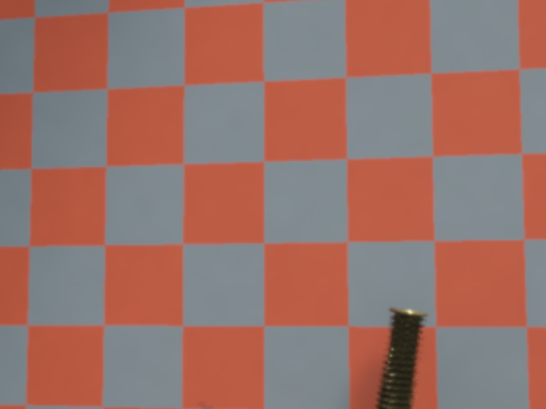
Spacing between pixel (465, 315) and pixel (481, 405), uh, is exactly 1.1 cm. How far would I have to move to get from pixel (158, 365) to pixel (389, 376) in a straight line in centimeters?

3 cm

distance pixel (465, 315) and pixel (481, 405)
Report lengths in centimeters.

1.1 cm

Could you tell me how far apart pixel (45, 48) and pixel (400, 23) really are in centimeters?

4.8 cm

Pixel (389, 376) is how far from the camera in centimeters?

9.7 cm

